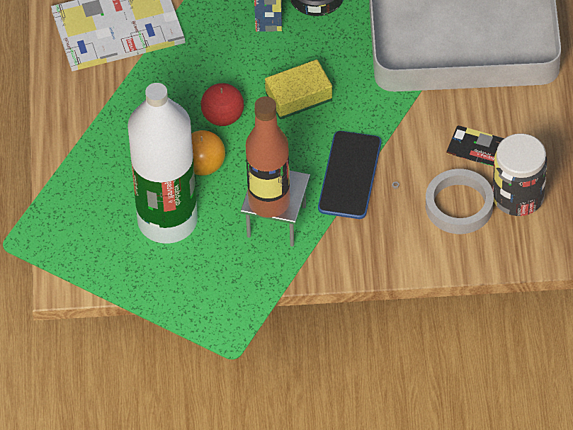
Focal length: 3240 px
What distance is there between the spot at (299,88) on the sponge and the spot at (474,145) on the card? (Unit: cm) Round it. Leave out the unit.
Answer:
27
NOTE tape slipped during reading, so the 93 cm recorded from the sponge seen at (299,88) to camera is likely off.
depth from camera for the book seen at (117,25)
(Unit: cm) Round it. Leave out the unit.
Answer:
492
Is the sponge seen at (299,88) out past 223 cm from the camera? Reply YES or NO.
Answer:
YES.
